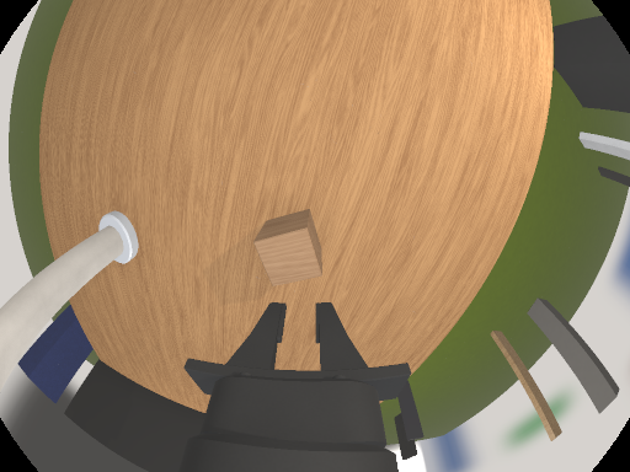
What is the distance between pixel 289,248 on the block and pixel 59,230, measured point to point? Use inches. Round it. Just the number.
23
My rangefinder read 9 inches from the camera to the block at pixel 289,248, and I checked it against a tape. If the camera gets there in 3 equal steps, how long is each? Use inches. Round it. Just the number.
3
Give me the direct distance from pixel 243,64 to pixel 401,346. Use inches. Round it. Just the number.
21
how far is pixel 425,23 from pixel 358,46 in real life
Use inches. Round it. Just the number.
4
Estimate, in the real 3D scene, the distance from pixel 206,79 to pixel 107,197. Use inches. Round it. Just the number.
10
